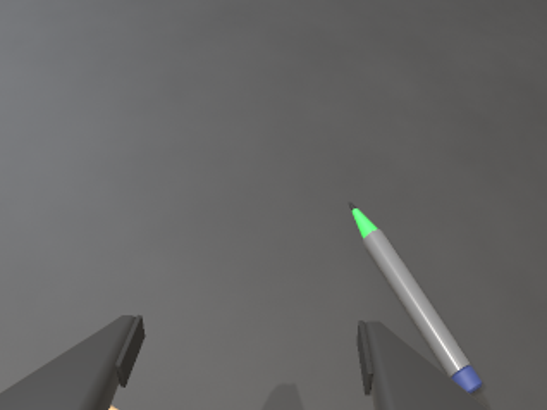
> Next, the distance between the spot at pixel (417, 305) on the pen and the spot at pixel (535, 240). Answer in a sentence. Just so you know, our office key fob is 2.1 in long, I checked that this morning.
The distance is about 3.3 in.
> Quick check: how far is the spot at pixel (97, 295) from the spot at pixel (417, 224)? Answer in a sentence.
I'd say 5.5 in.
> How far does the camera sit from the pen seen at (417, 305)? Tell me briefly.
About 7.9 in.
